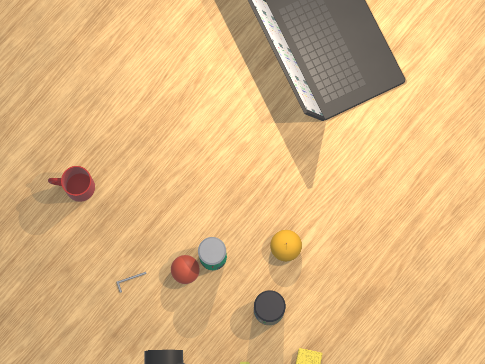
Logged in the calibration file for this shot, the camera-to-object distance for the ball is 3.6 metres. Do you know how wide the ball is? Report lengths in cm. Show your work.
Depth = 360.0 cm (as stated)
Edge pixels: (175, 279), (195, 259)
Apparent size = sqrt((195 - 175)**2 + (279 - 259)**2) = 28 px
Focal length ~ 1520 px
Actual size = depth * apparent size / focal length = 360.0 * 28 / 1520 = 6.6 cm
